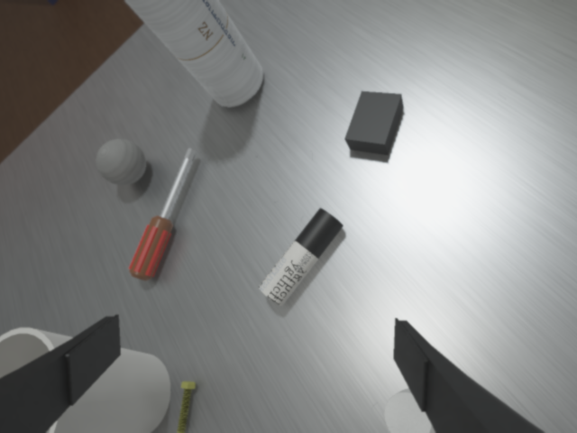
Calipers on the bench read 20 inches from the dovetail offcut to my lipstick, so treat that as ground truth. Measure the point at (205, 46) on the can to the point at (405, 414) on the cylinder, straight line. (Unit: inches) 10.7 inches
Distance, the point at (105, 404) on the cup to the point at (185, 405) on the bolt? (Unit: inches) 2.5 inches
